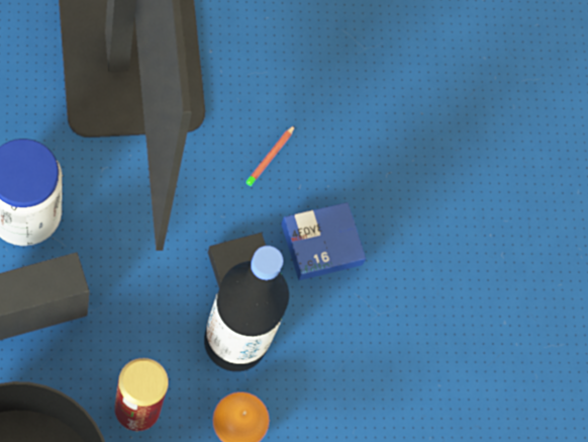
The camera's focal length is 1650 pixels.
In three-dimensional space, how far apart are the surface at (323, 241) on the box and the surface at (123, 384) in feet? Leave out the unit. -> 1.1
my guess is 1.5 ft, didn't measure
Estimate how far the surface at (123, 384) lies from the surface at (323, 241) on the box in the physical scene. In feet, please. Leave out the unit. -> 1.1
